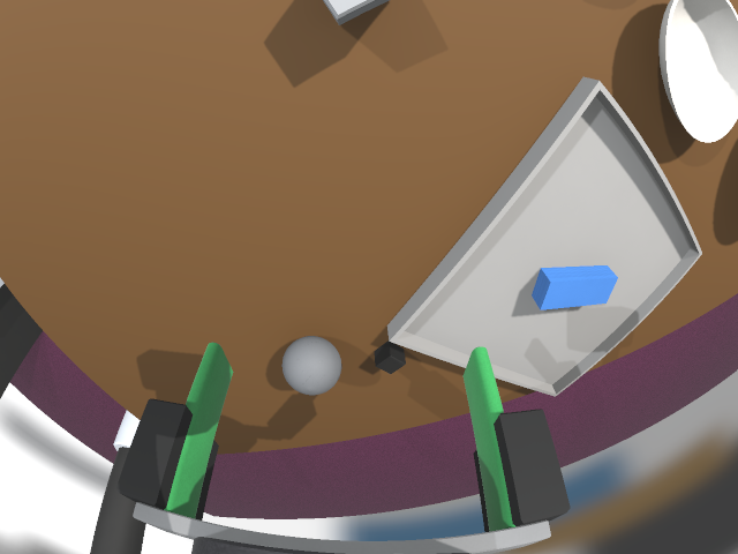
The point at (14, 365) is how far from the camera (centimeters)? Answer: Around 123.1 centimeters
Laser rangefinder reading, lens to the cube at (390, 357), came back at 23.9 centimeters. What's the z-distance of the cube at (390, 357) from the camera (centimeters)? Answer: 23.9 centimeters
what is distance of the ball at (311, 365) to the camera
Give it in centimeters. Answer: Around 21.3 centimeters
